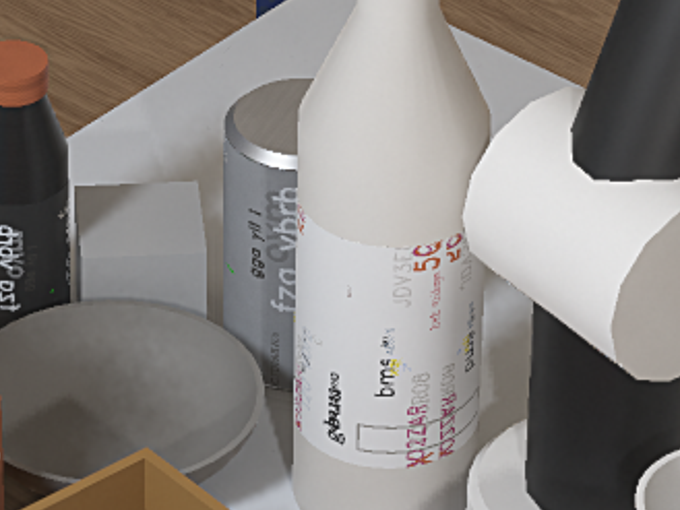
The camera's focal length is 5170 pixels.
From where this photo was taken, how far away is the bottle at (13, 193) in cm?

215 cm

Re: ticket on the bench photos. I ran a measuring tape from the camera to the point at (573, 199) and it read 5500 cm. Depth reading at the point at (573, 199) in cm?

It looks closer to 198 cm, so I'd double-check that 5500 cm.

